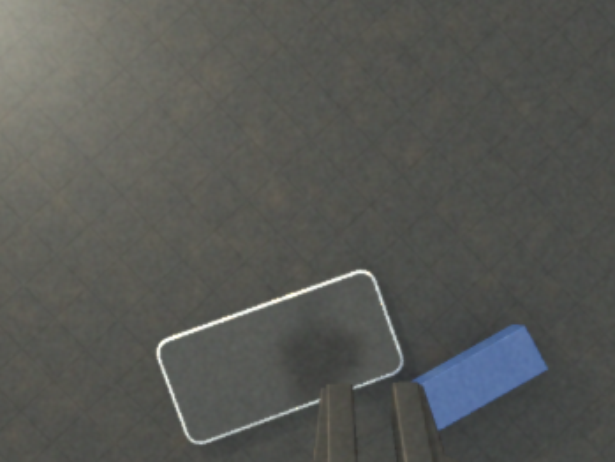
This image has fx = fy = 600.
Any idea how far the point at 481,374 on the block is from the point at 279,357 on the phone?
13.8 centimetres.

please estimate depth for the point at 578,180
42.9 centimetres.

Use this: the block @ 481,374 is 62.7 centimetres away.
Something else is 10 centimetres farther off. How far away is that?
72.7 centimetres.

